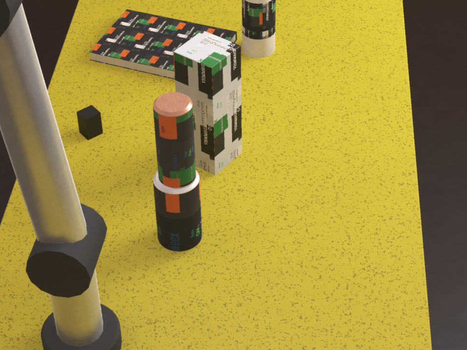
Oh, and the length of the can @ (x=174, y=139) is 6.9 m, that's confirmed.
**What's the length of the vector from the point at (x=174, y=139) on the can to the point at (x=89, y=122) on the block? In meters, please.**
0.36 m

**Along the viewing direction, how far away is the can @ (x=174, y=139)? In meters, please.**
1.4 m

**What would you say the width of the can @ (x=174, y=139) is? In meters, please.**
0.05 m

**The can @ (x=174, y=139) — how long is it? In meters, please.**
About 0.14 m, going by the photo. Is 6.9 m a typo?

